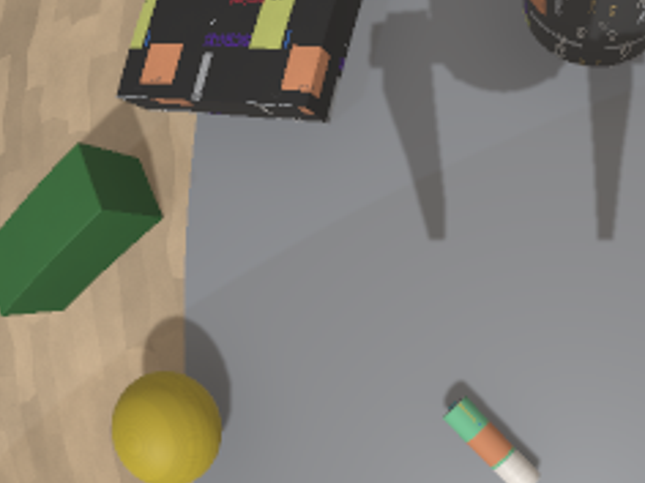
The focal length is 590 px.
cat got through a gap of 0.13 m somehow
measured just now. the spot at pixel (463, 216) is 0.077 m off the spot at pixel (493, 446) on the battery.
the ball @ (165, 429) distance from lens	0.188 m
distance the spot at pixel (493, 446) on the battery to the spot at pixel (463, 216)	0.077 m
